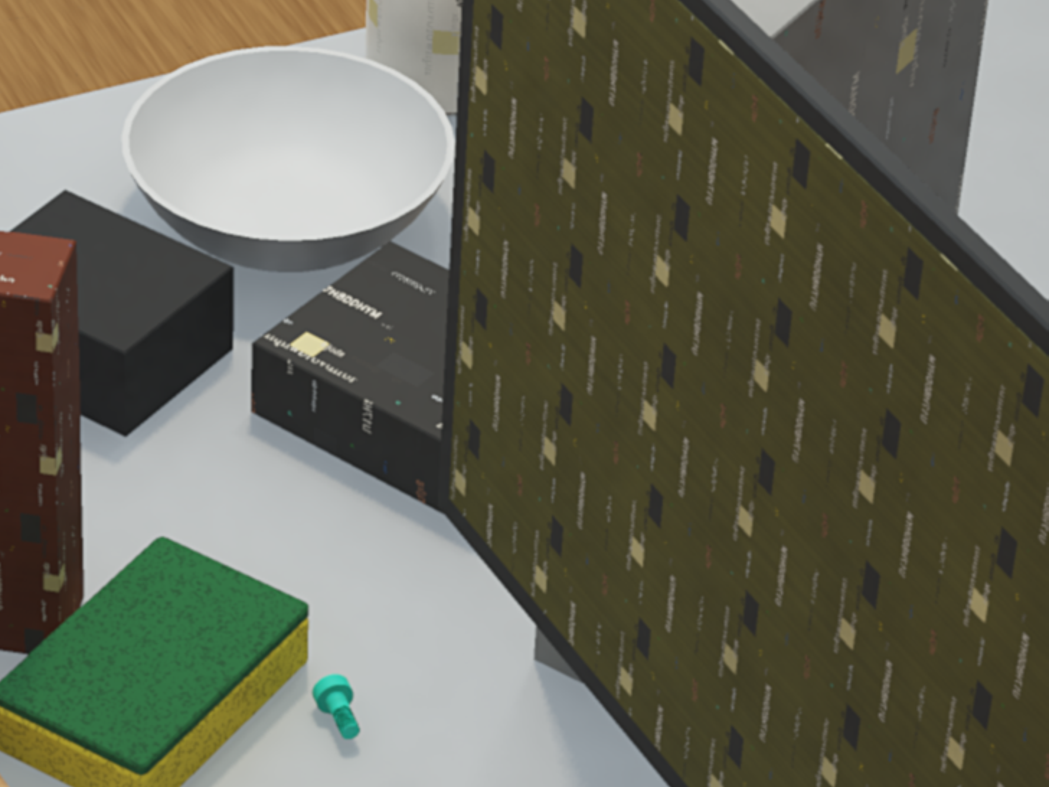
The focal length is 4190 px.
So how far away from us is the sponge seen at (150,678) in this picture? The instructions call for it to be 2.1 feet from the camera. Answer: About 5.3 feet
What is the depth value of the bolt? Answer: About 5.3 feet
